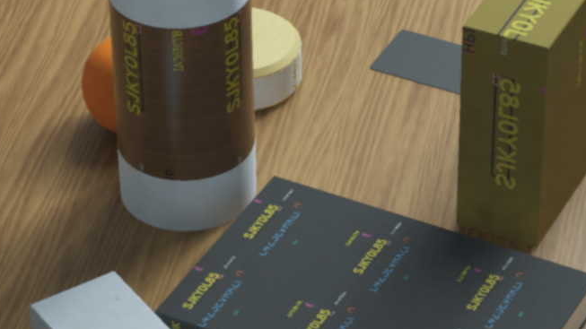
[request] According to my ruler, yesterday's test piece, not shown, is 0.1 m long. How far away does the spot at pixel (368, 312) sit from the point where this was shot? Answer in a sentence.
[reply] It's 1.59 m away.
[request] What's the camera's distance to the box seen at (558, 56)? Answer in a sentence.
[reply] I'd say 1.61 m.
